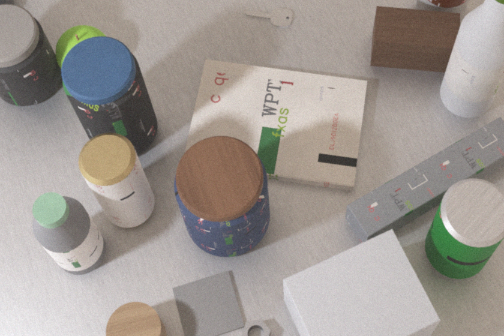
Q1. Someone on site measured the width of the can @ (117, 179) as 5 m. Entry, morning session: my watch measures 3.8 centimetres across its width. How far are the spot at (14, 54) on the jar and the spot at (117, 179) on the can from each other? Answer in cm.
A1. 19.2 centimetres

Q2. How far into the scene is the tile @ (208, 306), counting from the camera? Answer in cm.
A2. 88.5 centimetres

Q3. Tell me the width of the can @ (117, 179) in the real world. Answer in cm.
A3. I think there's been a mix-up: it looks like 5 centimetres, not 5 m.

